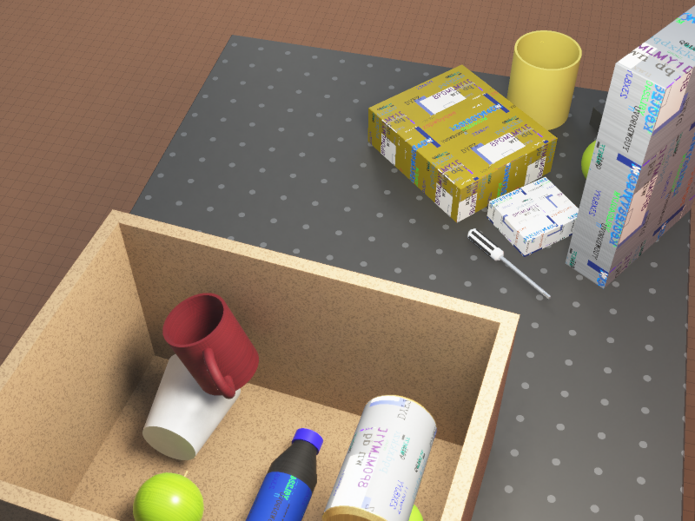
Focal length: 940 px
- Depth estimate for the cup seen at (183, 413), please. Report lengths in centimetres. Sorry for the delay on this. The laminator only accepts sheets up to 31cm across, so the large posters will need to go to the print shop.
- approximately 93cm
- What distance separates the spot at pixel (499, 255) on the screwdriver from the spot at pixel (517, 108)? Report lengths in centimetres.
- approximately 22.8cm
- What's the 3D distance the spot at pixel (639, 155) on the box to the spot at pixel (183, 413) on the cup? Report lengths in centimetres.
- approximately 53.2cm
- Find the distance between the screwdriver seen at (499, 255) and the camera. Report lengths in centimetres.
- approximately 114.8cm
